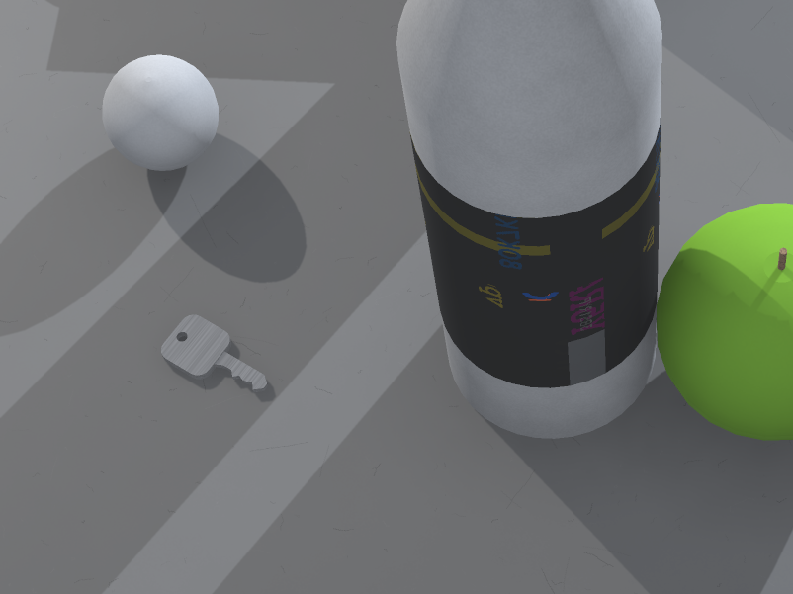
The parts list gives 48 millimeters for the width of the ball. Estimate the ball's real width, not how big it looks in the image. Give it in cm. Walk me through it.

Real size = 4.8 cm, as given
No estimate is needed, so the answer is 4.8 cm.
